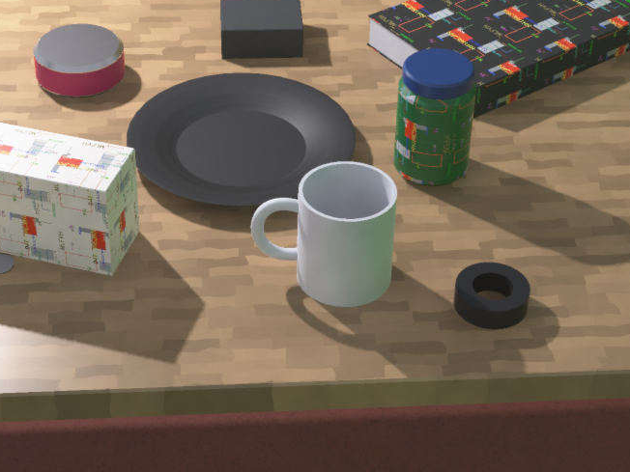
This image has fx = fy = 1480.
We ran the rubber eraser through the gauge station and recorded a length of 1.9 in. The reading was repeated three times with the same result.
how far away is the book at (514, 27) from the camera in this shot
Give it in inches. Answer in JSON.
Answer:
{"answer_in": 56.7}
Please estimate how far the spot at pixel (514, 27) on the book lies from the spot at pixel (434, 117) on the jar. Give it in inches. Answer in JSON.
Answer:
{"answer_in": 9.6}
